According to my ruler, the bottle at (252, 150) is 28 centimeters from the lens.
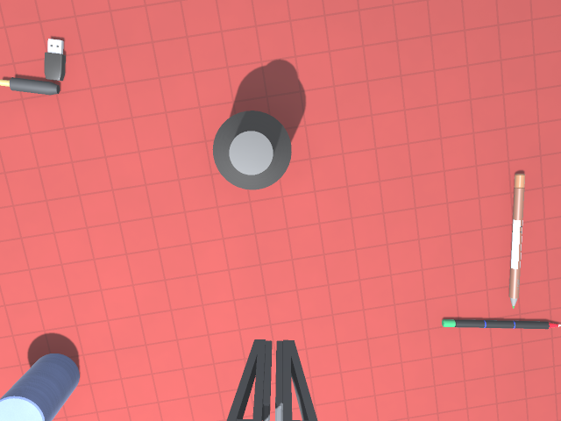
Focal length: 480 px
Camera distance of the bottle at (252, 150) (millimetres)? 280 millimetres
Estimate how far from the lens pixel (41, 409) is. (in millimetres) about 346 millimetres
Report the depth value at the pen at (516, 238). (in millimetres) about 401 millimetres
